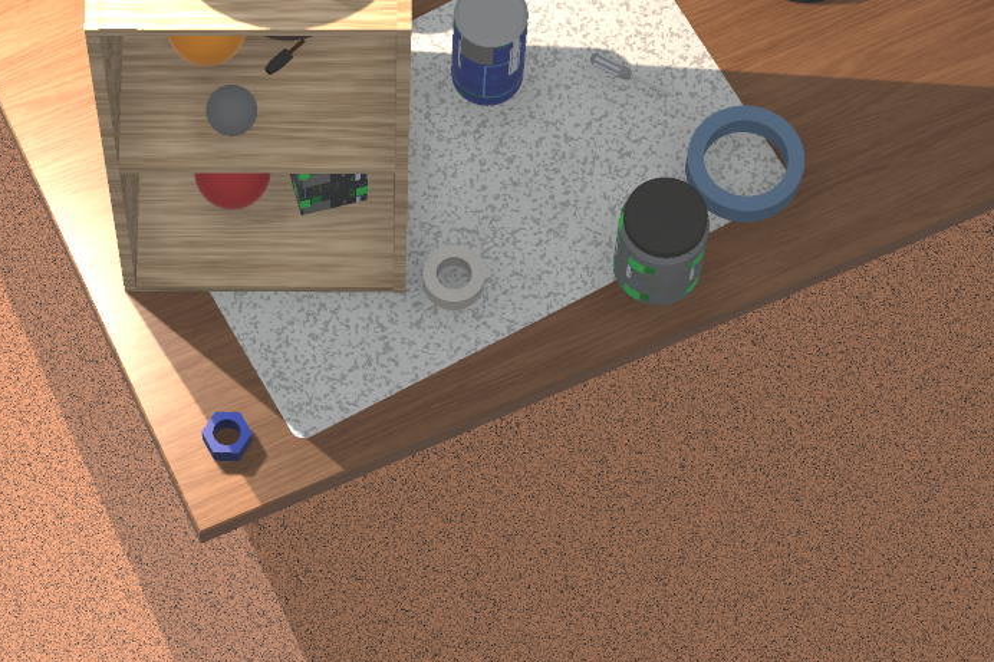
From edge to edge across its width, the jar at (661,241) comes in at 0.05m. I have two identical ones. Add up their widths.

Going by the figure you gave, it's 0.1m.

